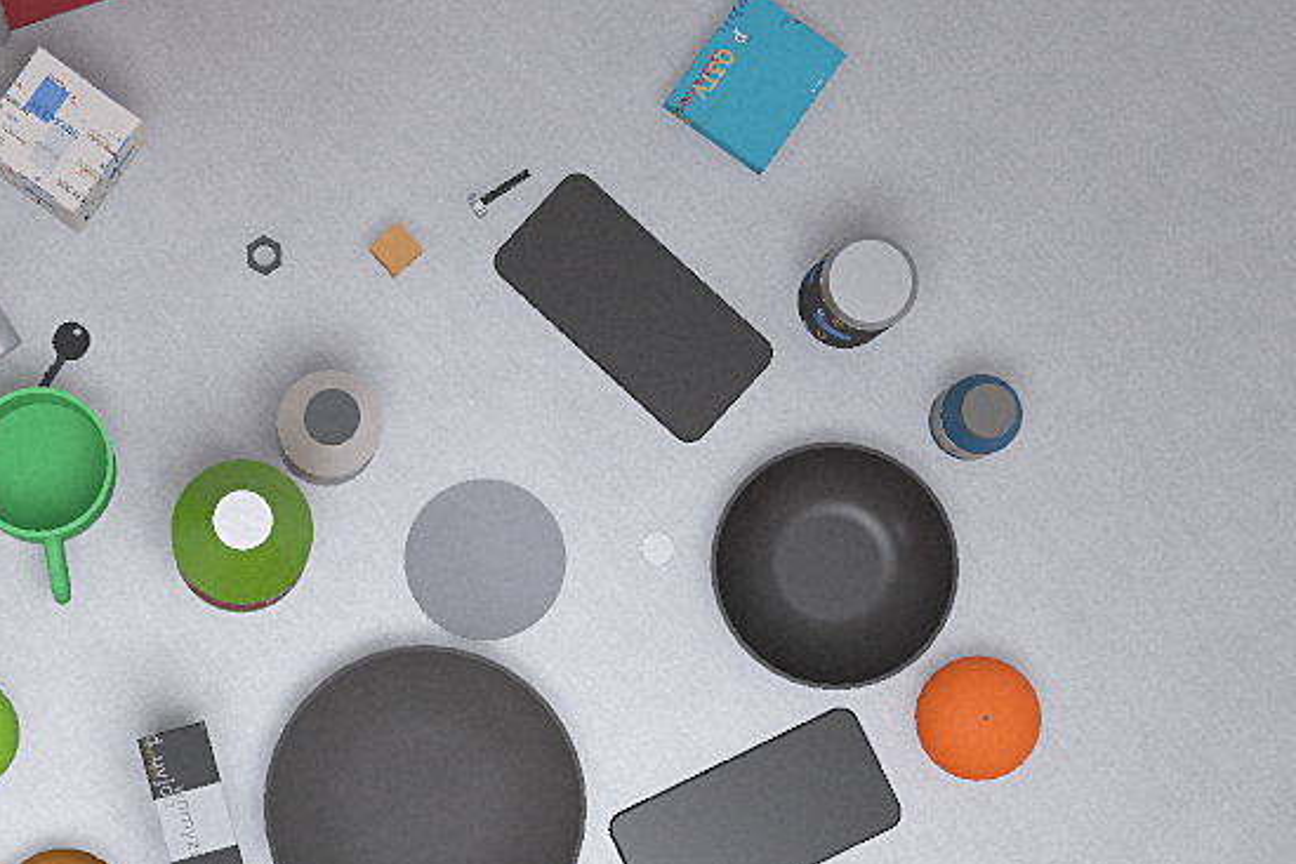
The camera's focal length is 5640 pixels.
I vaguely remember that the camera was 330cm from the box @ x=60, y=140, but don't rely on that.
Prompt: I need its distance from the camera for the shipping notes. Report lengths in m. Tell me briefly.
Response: 3.08 metres.

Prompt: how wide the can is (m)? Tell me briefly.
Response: Something like 0.05 metres.

